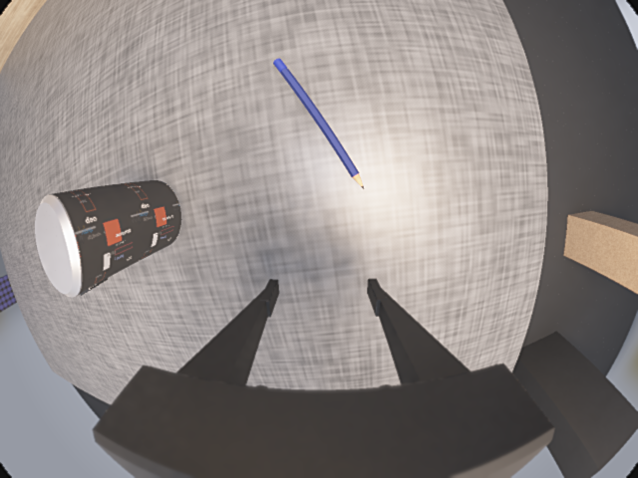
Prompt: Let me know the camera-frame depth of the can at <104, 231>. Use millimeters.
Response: 104 mm from the camera.

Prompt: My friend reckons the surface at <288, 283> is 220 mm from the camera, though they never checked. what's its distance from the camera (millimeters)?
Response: 209 mm, roughly.

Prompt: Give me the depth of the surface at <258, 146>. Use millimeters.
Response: 180 mm.

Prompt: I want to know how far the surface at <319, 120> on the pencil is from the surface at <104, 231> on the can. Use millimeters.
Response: Around 166 mm, point to point.

